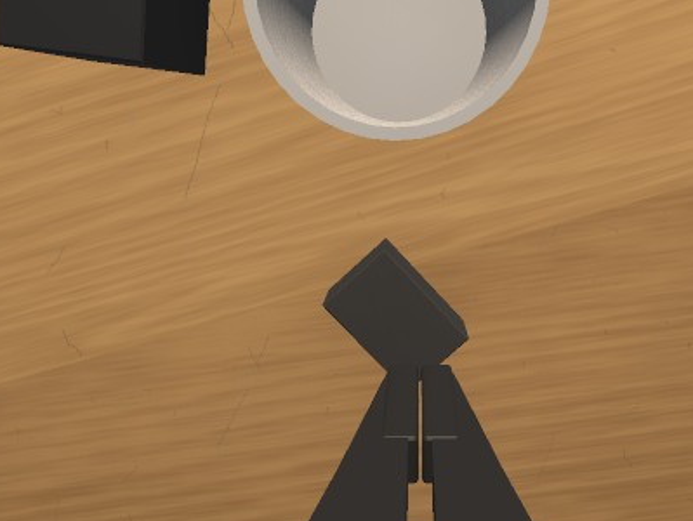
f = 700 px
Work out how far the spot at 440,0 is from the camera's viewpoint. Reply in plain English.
9.7 inches, roughly.
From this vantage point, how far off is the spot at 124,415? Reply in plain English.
It's 11.5 inches away.
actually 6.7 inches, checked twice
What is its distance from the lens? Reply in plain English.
The camera is 6.7 inches from the spot at 124,415.
